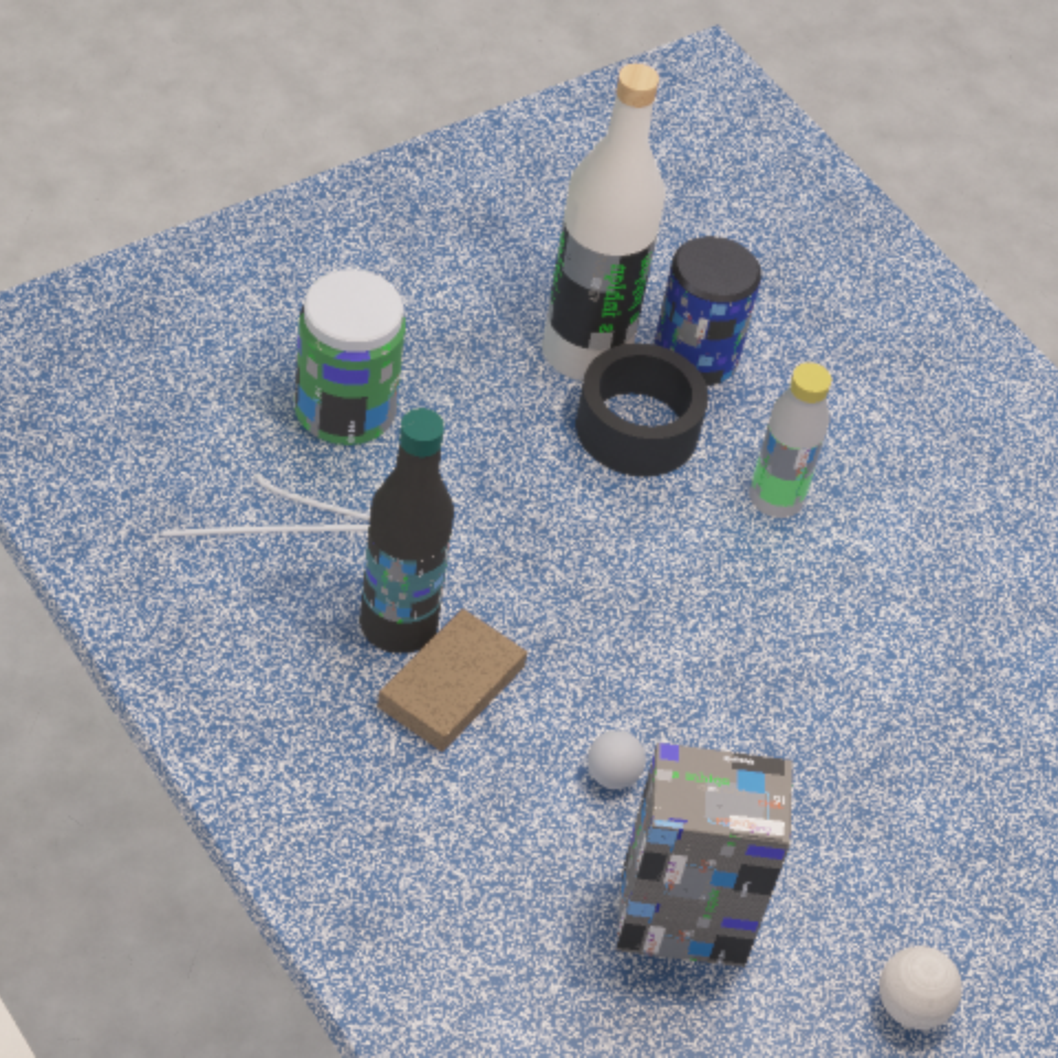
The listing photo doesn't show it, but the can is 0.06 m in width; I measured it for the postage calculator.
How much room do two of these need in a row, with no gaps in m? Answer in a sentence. Going by the figure you gave, it's 0.12 m.
